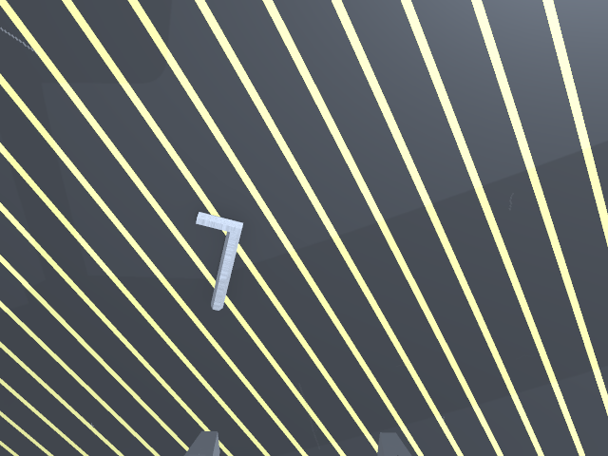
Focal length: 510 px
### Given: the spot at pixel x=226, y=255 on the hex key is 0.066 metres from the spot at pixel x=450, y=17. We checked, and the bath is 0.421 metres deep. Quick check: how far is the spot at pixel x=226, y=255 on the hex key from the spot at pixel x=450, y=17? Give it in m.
0.066 metres

